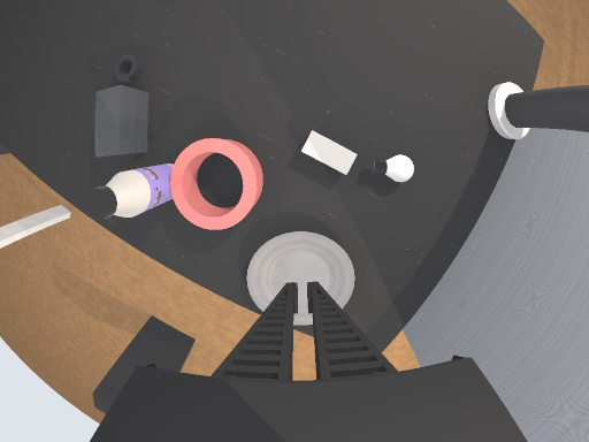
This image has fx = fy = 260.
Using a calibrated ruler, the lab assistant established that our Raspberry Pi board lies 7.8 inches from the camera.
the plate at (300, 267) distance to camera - 14.1 inches
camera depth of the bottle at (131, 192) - 8.6 inches
